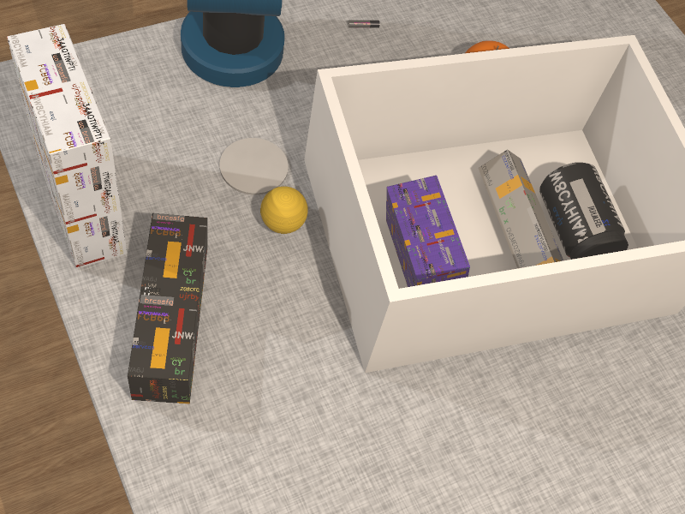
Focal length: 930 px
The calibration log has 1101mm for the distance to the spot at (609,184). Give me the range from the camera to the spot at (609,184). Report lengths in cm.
110.1 centimeters
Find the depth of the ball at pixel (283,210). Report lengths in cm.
about 97.6 centimeters
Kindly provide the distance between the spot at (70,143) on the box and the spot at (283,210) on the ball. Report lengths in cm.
about 24.9 centimeters
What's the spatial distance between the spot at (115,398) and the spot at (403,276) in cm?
about 32.5 centimeters
